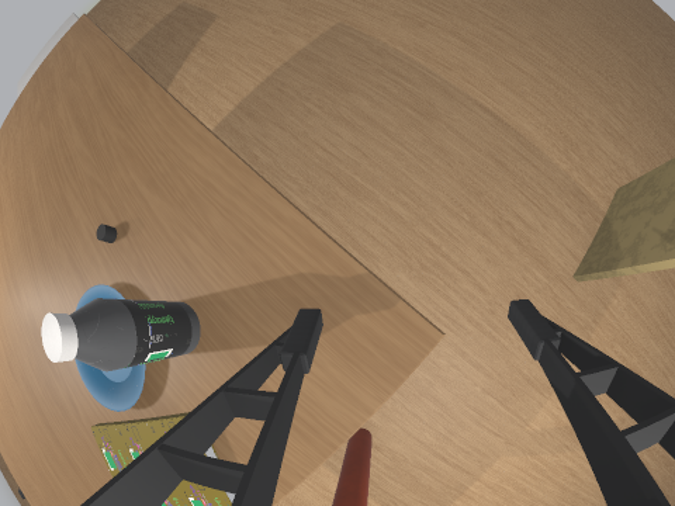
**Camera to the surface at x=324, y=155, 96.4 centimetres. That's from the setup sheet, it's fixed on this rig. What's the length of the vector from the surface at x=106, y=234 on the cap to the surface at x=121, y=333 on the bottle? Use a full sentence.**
As the crow flies, the surface at x=106, y=234 on the cap to the surface at x=121, y=333 on the bottle is 14.1 centimetres.

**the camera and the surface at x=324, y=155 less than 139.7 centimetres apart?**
Yep.

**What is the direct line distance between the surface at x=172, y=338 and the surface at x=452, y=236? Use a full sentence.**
The distance from the surface at x=172, y=338 to the surface at x=452, y=236 is 83.1 centimetres.

